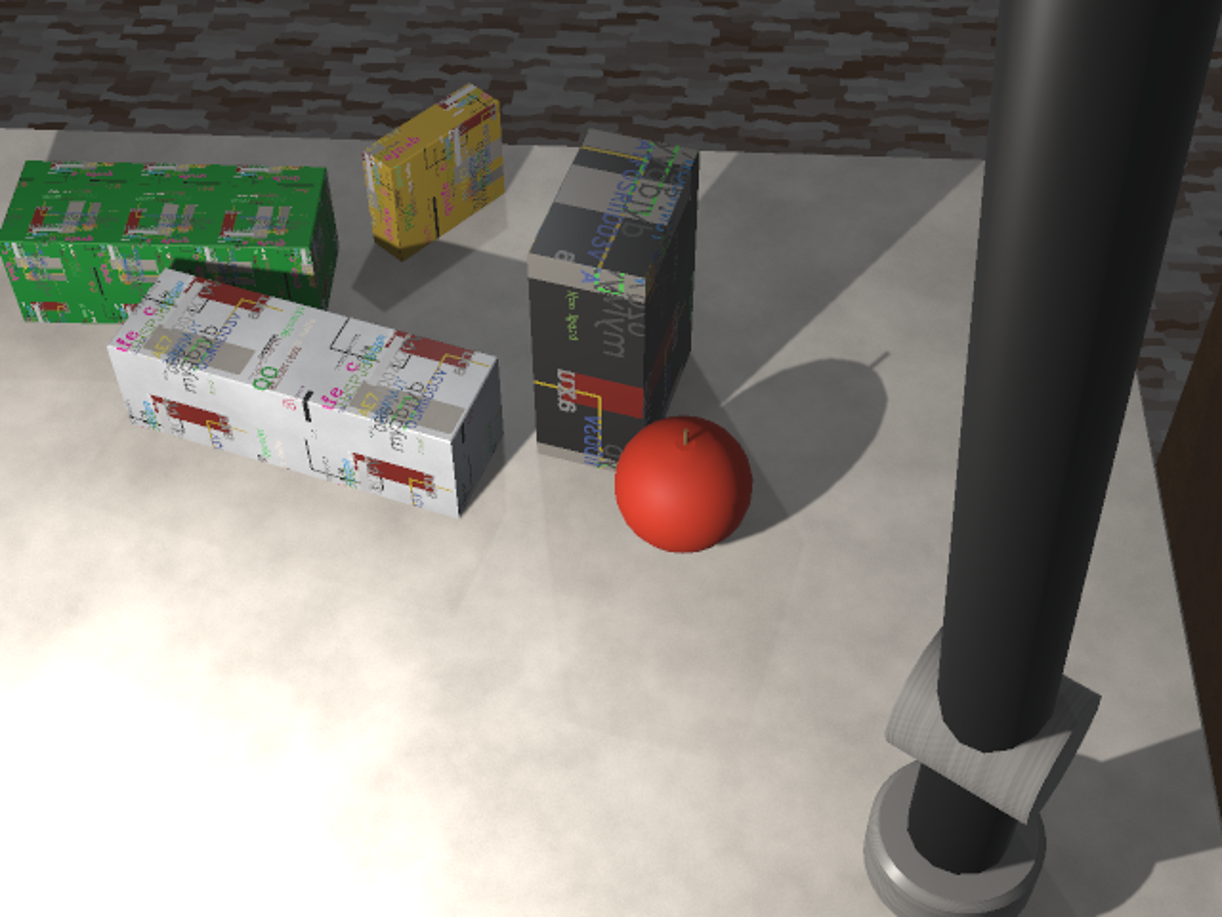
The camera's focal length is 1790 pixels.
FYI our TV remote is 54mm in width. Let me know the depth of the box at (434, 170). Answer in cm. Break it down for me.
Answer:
Physical span ≈ 9.8 cm
Edges: (370, 213), (499, 131)
Span in the image = √((499 − 370)² + (213 − 131)²) = 153 px
Distance from the camera = focal length × physical span ÷ span in the image = 1790 × 9.8 ÷ 153 = 114.7 cm
